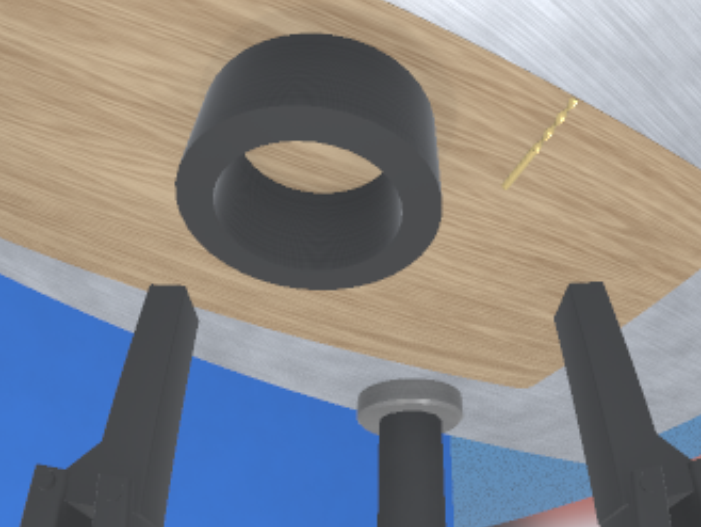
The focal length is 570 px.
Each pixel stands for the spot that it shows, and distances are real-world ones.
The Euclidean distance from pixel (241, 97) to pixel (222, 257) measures 83 millimetres.
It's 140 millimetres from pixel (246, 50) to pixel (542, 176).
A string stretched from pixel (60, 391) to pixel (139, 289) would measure 297 millimetres.
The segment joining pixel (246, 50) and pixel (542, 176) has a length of 140 millimetres.
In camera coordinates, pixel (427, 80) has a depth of 209 millimetres.
